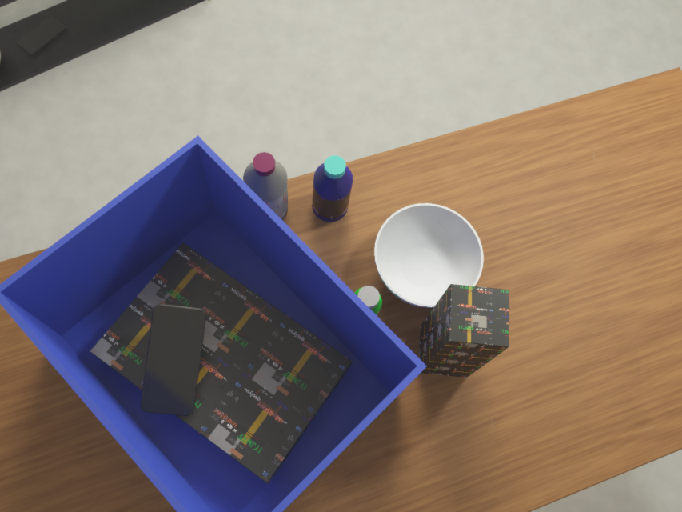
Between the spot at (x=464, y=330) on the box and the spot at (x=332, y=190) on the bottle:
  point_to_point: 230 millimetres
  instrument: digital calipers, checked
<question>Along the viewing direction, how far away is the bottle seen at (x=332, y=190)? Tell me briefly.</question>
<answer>766 millimetres.</answer>
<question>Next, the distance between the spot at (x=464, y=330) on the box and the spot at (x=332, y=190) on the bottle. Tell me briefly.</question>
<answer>I get 230 millimetres.</answer>
